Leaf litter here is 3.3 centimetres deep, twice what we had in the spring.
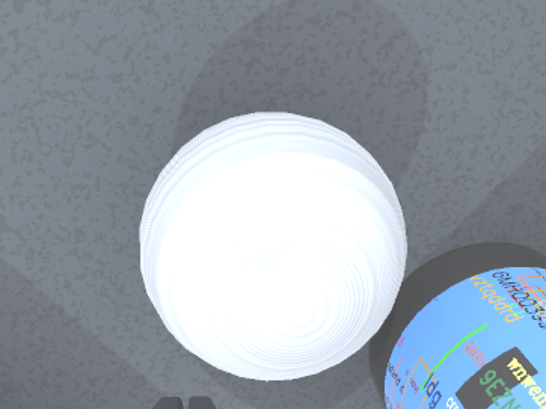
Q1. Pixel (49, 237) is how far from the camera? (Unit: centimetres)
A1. 18.5 centimeters

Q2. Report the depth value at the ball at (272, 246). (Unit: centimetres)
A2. 13.5 centimeters

